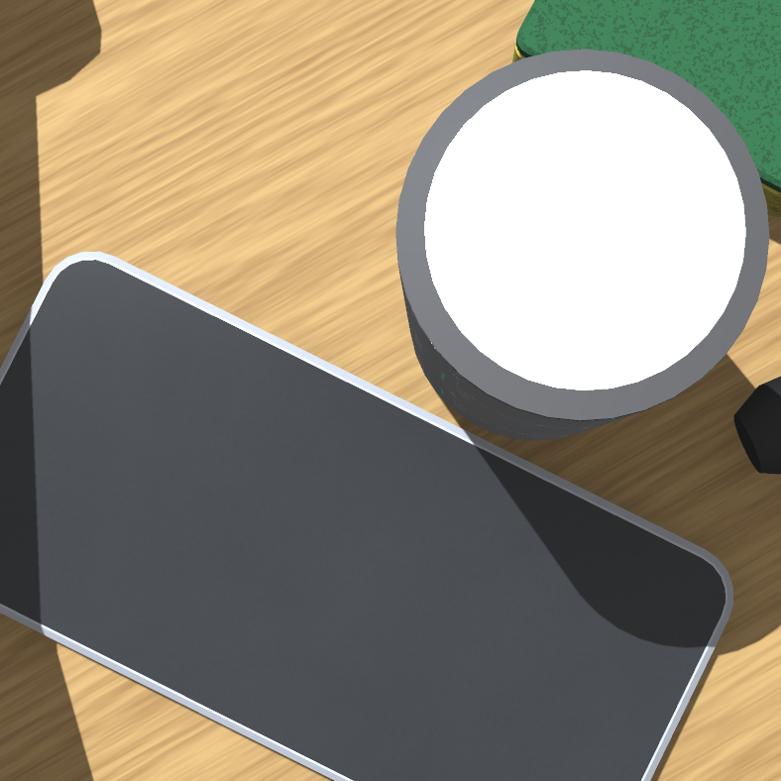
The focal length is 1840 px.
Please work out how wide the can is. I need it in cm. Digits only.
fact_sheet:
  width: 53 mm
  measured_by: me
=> 5.3
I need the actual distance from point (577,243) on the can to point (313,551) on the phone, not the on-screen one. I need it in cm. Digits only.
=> 14.3
